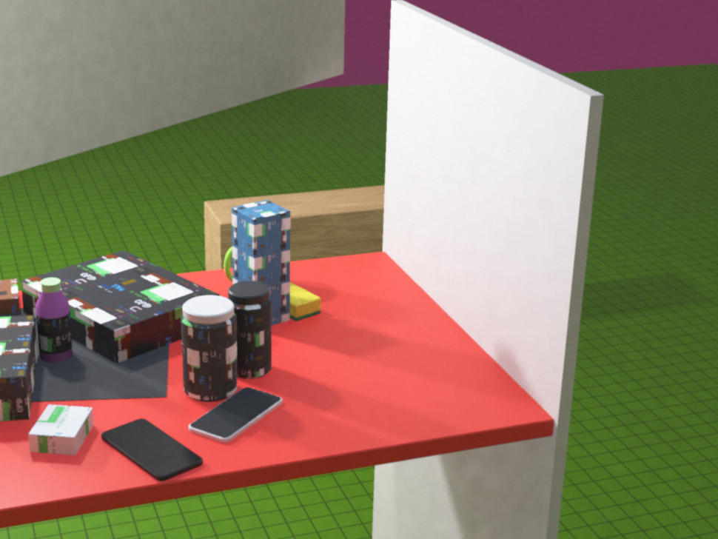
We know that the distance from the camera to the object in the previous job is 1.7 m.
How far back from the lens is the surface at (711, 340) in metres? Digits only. 3.86
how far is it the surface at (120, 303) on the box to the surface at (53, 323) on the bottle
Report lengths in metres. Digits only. 0.13
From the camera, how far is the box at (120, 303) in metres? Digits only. 1.99
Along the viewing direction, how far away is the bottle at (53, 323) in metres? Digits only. 1.89
